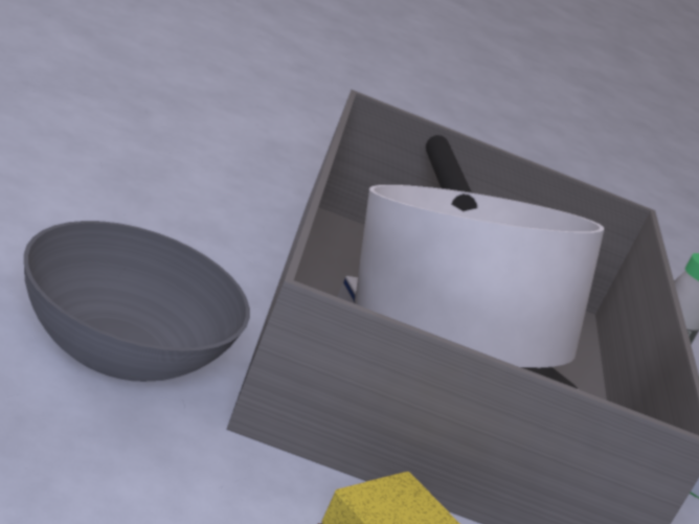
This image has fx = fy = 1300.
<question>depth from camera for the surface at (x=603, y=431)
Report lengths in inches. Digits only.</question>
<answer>33.1</answer>
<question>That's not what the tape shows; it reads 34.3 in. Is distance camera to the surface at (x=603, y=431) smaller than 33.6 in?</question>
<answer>Nope</answer>
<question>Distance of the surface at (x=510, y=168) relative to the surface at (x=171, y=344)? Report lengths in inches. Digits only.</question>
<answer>16.6</answer>
